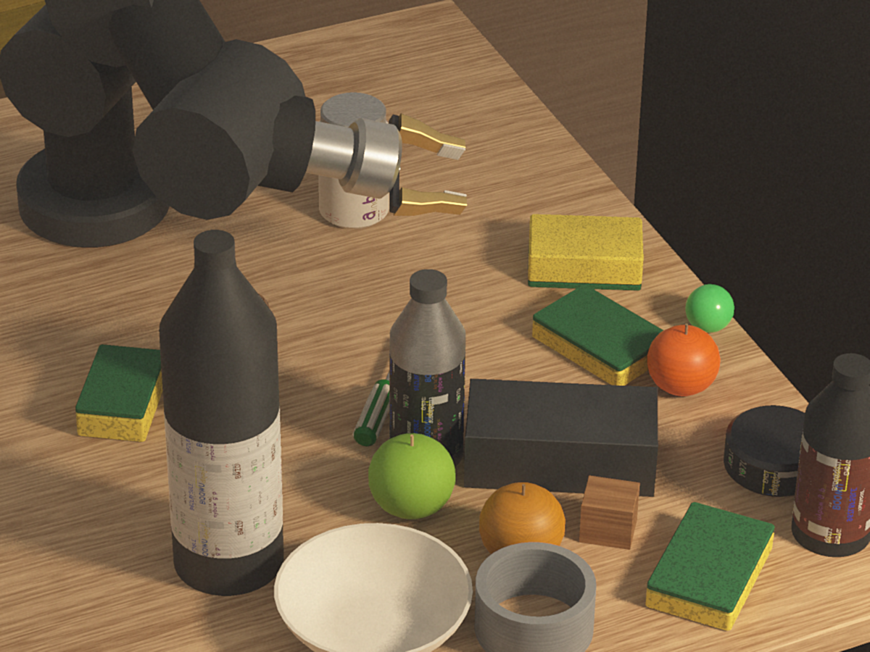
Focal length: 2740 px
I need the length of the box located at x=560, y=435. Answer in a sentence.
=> The longest visible dimension of the box located at x=560, y=435 is 0.16 meters.
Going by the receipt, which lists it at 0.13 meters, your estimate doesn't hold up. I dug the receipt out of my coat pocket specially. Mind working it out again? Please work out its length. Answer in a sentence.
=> Along its longest axis, the box located at x=560, y=435 measures 0.13 meters.
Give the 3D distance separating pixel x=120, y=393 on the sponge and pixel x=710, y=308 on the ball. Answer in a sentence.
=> A straight line from pixel x=120, y=393 on the sponge to pixel x=710, y=308 on the ball would be 0.43 meters long.
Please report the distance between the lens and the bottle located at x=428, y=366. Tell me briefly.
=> The bottle located at x=428, y=366 sits 1.83 meters from the camera.
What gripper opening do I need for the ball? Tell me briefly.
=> Width-wise, the ball comes in at 0.03 meters.
